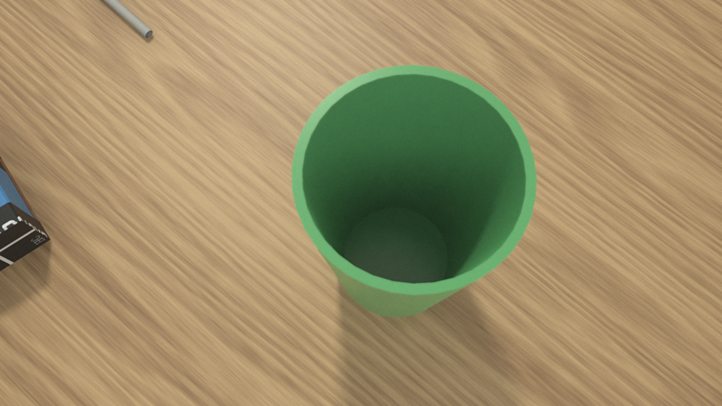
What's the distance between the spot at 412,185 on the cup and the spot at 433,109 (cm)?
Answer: about 5 centimetres
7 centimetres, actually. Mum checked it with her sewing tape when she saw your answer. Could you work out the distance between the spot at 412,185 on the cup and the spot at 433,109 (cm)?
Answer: 7 centimetres
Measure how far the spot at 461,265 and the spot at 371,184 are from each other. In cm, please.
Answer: about 6 centimetres
